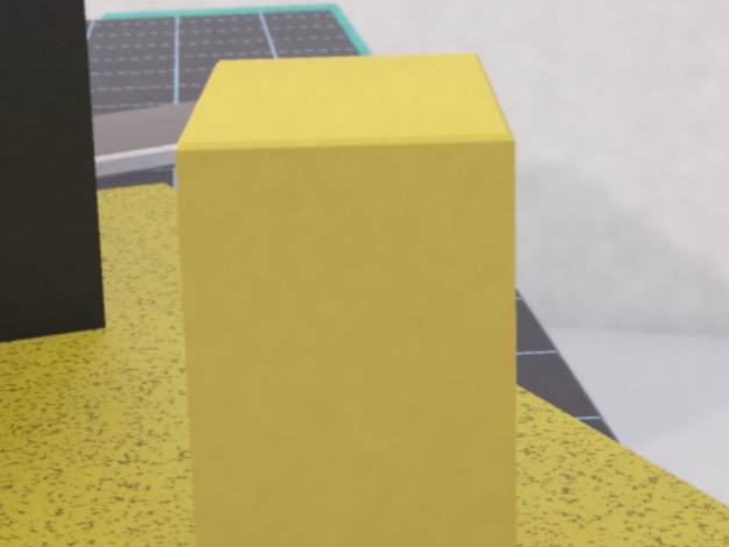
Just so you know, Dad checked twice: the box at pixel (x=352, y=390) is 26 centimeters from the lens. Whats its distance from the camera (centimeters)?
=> 26 centimeters
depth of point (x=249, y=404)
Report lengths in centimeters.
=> about 26 centimeters
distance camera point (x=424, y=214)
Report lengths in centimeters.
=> about 25.4 centimeters
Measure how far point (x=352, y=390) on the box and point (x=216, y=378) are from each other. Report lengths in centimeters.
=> about 1.8 centimeters
